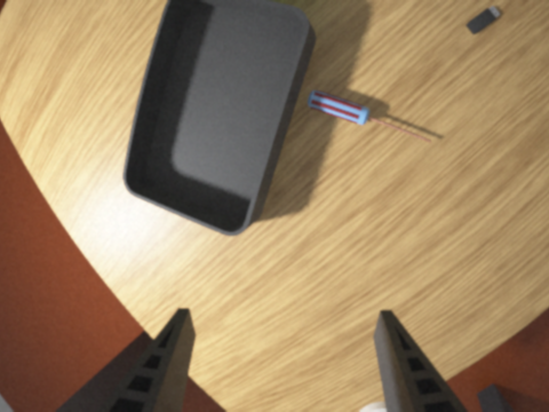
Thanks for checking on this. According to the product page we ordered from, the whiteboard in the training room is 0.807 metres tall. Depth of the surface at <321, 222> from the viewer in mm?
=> About 441 mm
